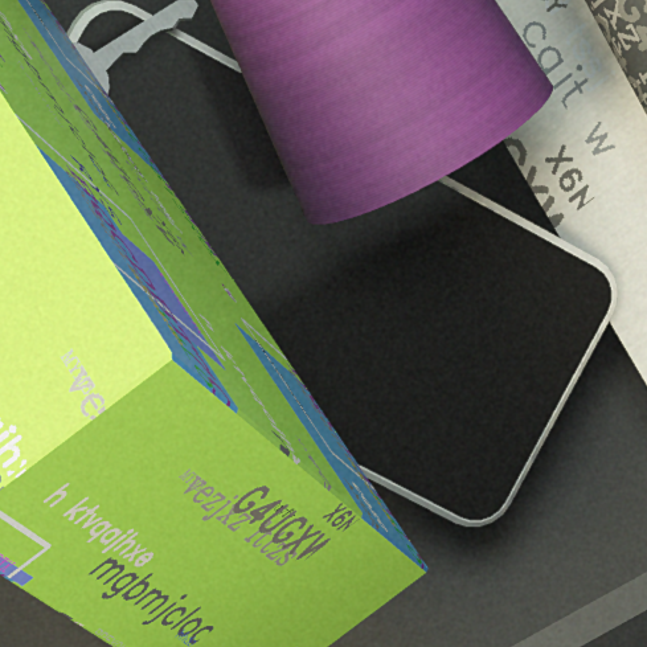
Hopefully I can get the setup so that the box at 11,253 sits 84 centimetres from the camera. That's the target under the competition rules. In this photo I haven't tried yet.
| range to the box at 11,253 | 71.1 centimetres |
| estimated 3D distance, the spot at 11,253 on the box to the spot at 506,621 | 31.3 centimetres |
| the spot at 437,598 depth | 99.1 centimetres |
